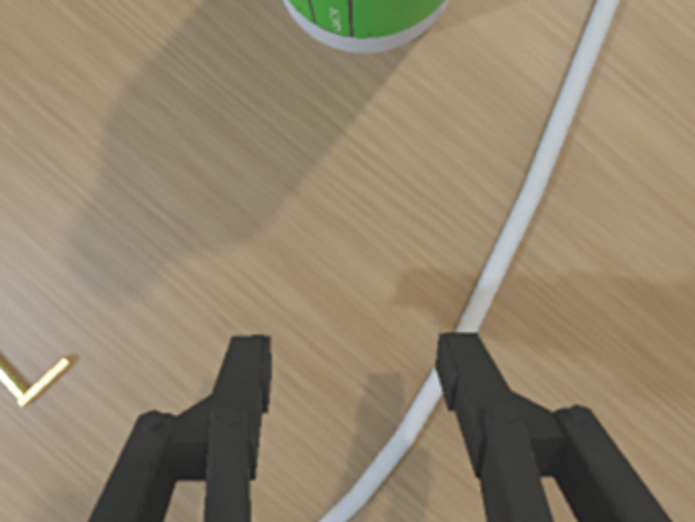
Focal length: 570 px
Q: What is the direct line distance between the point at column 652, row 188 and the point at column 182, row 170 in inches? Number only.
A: 5.8
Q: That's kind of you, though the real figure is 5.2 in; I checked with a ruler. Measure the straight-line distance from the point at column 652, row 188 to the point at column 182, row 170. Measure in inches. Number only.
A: 5.2
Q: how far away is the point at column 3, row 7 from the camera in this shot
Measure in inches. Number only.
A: 6.4
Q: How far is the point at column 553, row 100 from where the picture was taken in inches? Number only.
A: 6.4
